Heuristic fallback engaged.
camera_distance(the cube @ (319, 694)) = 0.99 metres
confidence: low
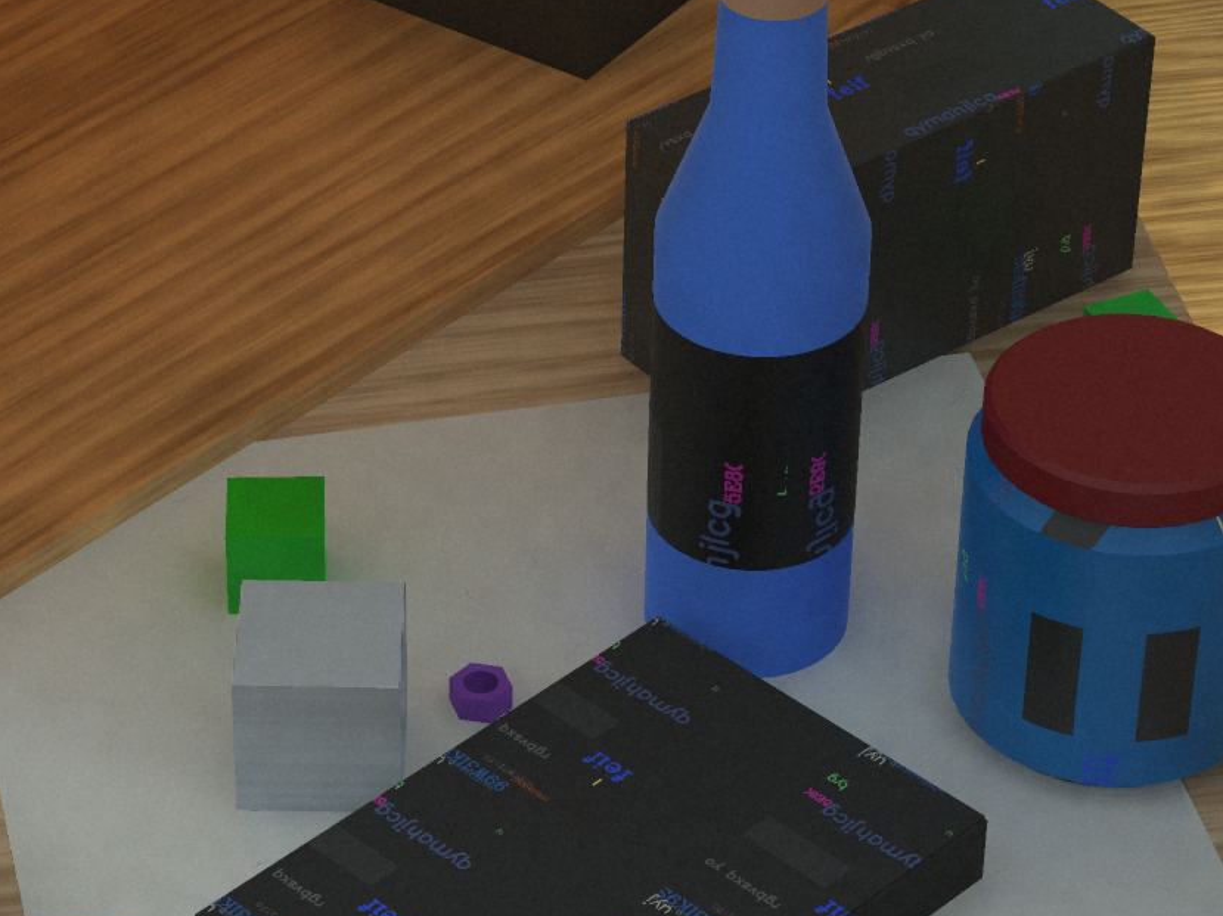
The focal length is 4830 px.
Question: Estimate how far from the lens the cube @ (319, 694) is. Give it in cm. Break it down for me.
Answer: Physical span ~ 4.8 cm
Opposite edges: (232, 694), (406, 697)
Span in the image = sqrt((406 - 232)**2 + (697 - 694)**2) = 174 px
Depth = focal length * physical span / span in the image = 4830 * 4.8 / 174 = 133.2 cm
